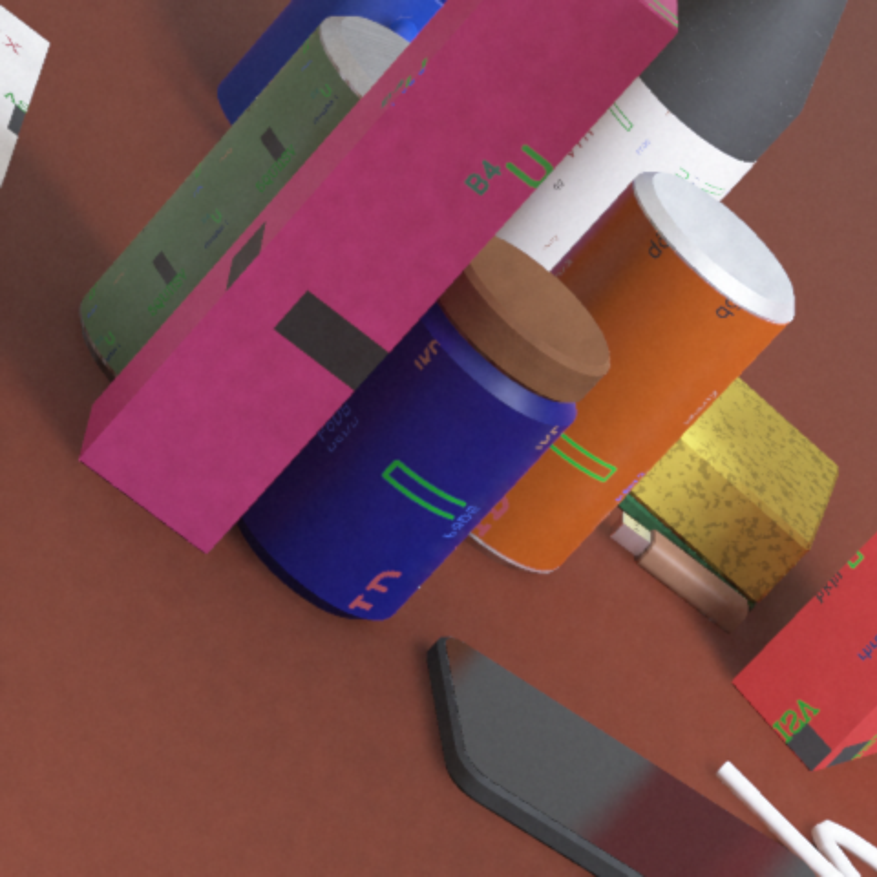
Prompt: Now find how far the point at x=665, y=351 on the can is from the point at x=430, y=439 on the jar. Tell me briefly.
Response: Somewhere around 0.14 m.

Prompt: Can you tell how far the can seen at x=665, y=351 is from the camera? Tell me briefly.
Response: About 1.37 m from the camera.

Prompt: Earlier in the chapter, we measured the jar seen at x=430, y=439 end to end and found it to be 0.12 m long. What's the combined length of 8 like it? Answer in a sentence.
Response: That would be 0.96 m.

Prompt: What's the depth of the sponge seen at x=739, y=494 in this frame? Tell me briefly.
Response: 1.55 m from the camera.

